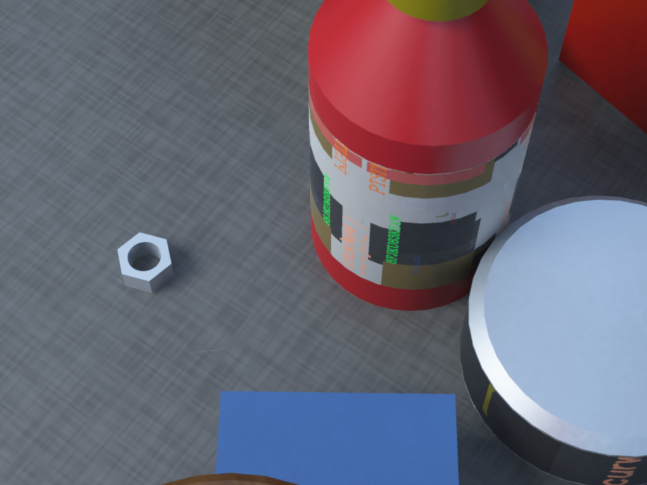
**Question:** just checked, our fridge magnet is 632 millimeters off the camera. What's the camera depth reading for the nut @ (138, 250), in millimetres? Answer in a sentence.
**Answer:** It's about 408 millimeters away.

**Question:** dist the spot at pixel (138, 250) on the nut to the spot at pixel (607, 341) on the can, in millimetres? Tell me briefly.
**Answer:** Just about 153 millimeters.

